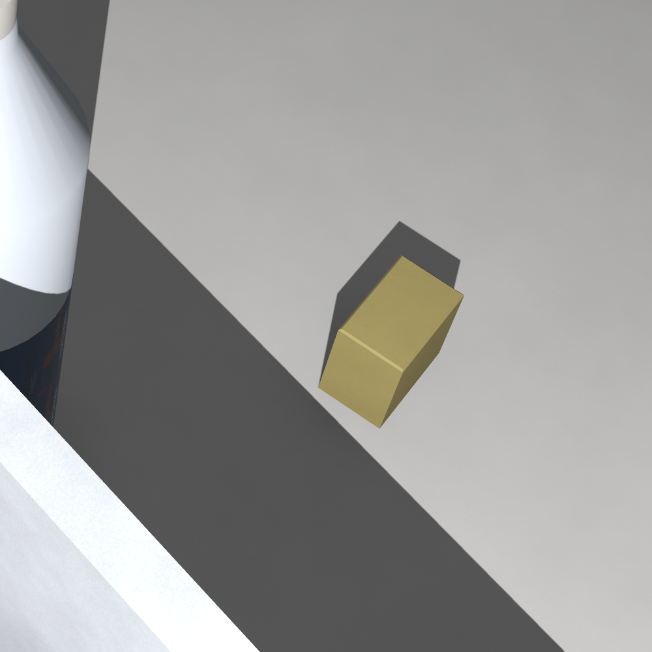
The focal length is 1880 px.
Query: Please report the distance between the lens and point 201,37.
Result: 101.9cm or so.
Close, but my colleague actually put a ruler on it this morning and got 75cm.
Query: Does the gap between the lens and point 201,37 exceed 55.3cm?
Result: yes
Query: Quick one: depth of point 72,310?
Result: 66.7cm from the camera.
